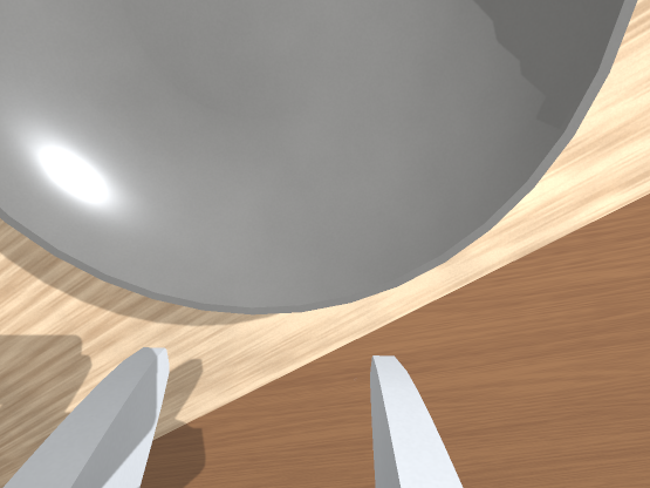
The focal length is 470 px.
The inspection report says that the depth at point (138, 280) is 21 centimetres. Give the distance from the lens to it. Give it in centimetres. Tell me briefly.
21 centimetres from the camera.

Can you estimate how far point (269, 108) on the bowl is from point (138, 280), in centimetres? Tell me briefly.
Straight line: 9.8 centimetres.

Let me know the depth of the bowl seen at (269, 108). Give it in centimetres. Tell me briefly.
The camera is 21.7 centimetres from the bowl seen at (269, 108).

